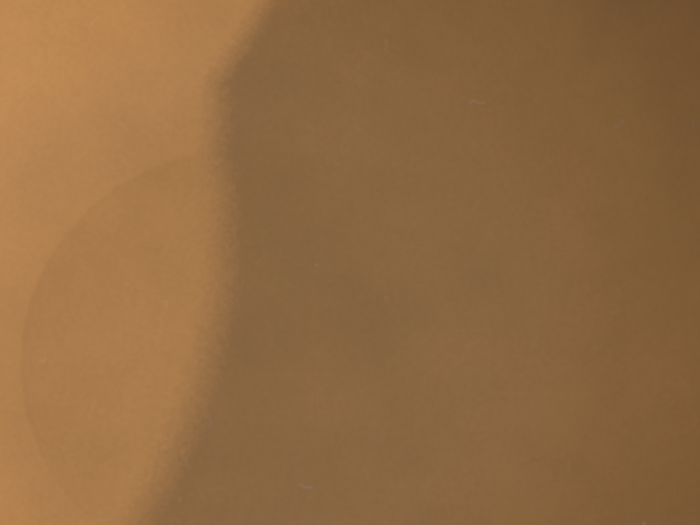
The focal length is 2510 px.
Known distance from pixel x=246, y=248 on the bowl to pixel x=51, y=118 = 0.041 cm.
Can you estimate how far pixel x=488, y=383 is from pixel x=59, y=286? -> Approximately 0.076 m.
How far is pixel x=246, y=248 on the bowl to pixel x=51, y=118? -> I think there's been a mix-up: it looks like 0.041 m, not 0.041 cm.
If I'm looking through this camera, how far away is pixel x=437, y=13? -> Approximately 0.441 m.
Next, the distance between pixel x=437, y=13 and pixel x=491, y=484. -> Approximately 0.083 m.
